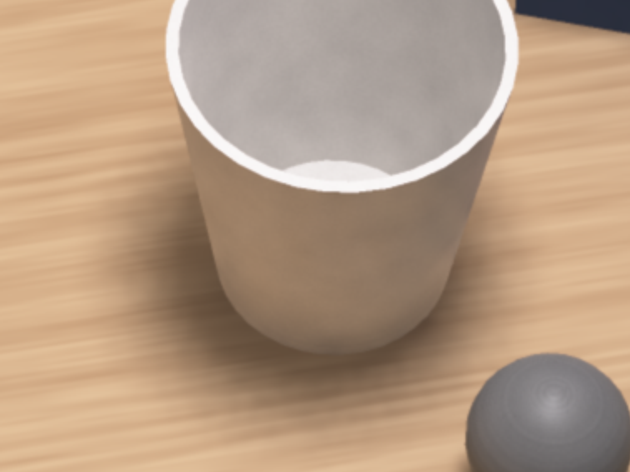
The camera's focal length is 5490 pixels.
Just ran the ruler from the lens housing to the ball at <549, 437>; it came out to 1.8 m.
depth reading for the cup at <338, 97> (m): 1.89
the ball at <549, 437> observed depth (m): 1.8
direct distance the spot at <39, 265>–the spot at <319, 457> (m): 0.12
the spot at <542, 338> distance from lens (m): 1.88
